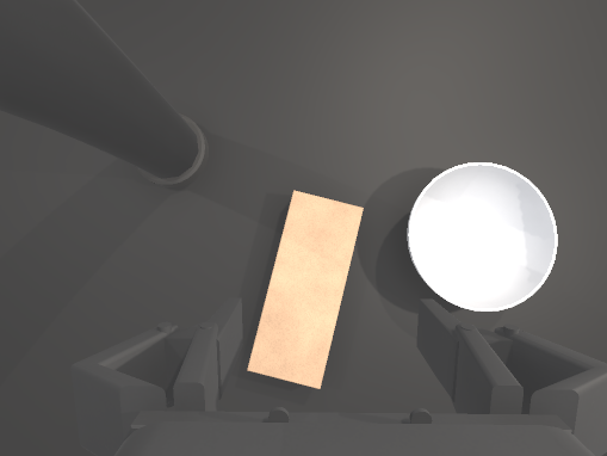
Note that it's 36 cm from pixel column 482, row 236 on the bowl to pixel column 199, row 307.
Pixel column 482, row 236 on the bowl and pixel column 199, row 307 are 36 cm apart.
